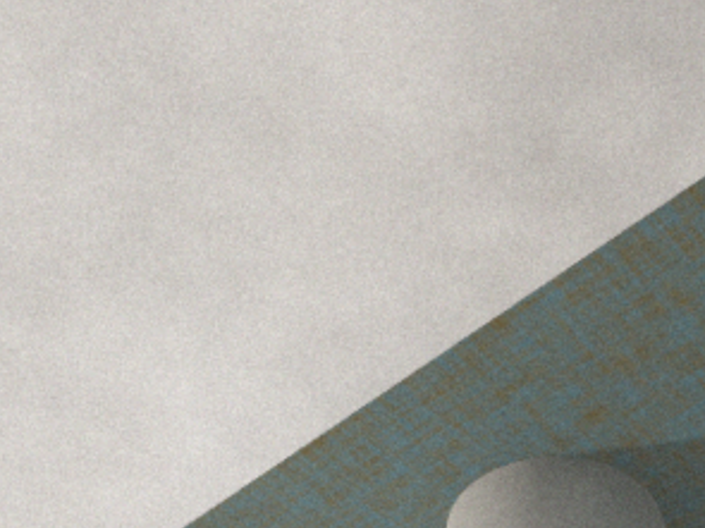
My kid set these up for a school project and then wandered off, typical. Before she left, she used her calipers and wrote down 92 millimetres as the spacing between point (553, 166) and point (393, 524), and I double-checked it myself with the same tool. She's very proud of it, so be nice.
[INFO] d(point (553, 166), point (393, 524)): 92 millimetres.
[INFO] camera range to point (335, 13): 142 millimetres.
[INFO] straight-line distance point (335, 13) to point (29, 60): 50 millimetres.
